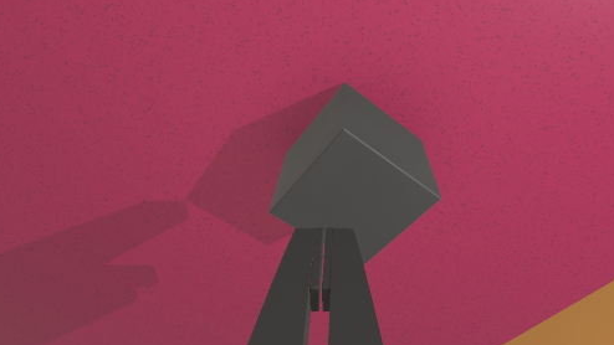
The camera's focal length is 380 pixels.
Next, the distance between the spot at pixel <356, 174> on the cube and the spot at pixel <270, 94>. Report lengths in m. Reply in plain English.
~0.068 m
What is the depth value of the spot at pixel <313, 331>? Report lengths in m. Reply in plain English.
Estimated at 0.292 m.
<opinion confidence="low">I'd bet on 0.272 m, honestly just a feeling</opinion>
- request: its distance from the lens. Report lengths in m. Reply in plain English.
0.292 m, roughly.
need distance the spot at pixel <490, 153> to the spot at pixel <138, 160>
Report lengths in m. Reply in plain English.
They're about 0.194 m apart.
